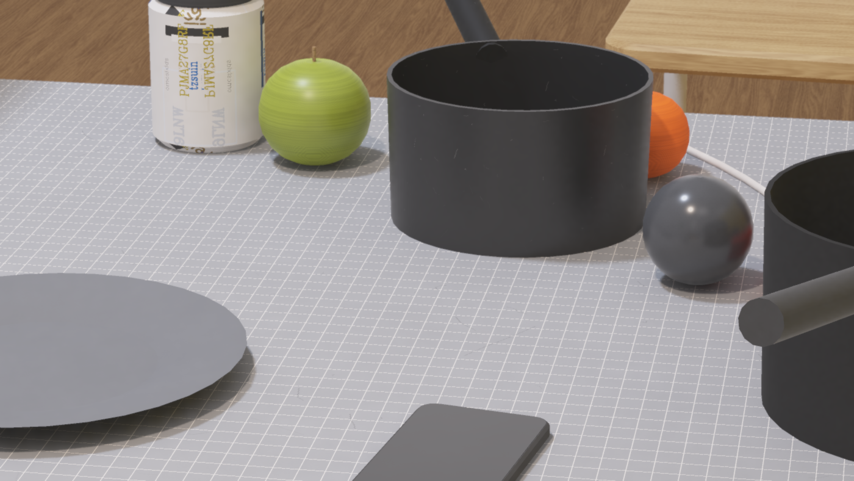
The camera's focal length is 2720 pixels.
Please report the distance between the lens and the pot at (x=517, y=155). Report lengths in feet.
5.5 feet
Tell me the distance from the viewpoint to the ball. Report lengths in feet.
5.2 feet
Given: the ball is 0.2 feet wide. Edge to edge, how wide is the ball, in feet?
0.2 feet
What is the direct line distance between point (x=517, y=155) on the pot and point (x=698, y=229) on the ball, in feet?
0.4 feet
